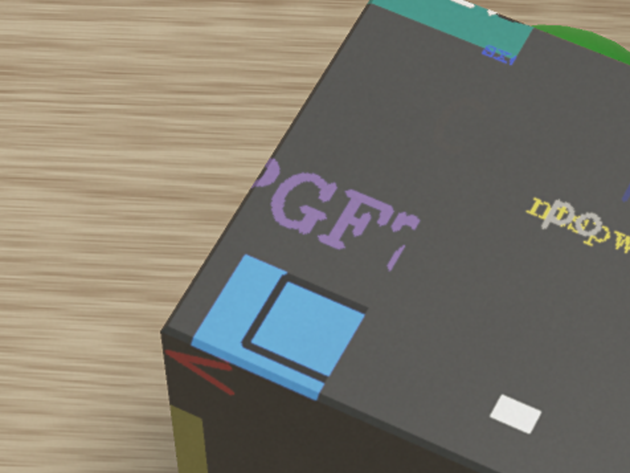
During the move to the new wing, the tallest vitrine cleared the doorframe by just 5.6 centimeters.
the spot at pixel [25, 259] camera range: 55.7 centimeters.
